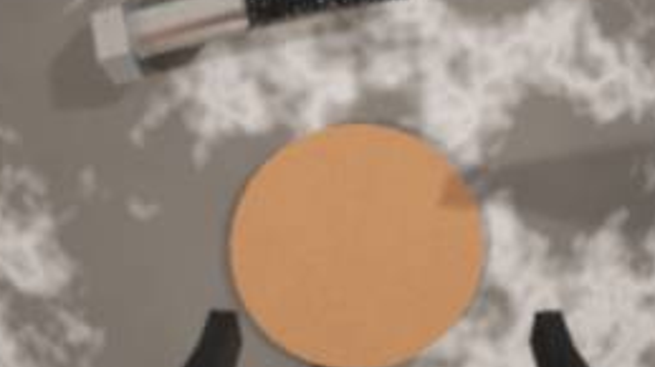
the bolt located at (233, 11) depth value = 16.9 cm
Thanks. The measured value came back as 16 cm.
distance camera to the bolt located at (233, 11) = 16 cm
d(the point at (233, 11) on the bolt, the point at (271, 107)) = 3.4 cm
